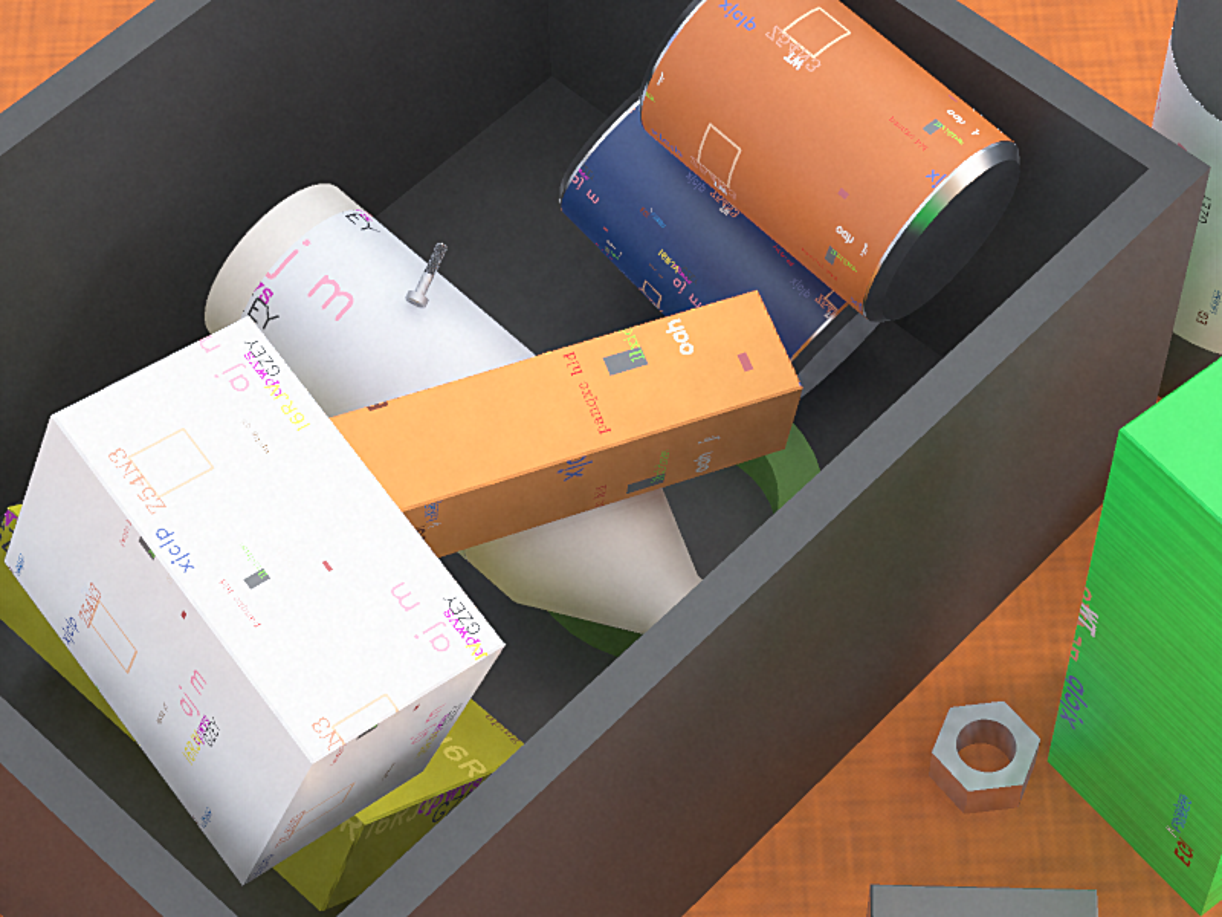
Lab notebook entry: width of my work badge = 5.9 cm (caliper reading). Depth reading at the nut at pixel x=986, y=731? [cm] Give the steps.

Physical size ≈ 3.2 cm
Edges: (938, 739), (1029, 776)
Size in the image = sqrt((1029 - 938)^2 + (776 - 739)^2) = 98 px
Focal length ≈ 2980 px
Depth = focal length * physical size / size in the image = 2980 * 3.2 / 98 = 97.3 cm
